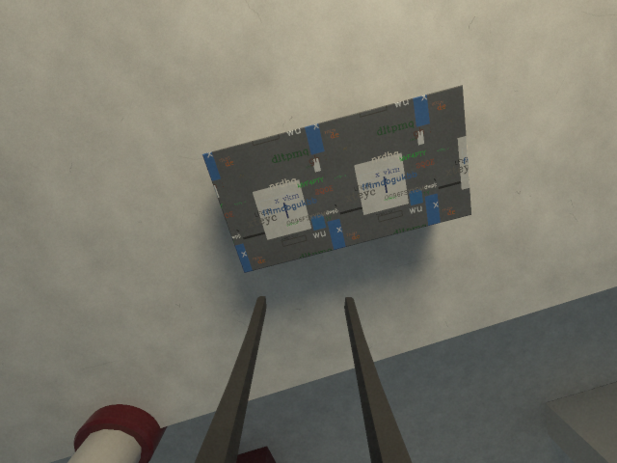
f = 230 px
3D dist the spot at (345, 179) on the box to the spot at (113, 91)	21 centimeters
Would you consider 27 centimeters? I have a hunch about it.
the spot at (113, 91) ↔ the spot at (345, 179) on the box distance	21 centimeters
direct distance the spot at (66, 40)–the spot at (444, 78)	32 centimeters
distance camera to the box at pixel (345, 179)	18 centimeters
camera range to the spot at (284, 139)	17 centimeters
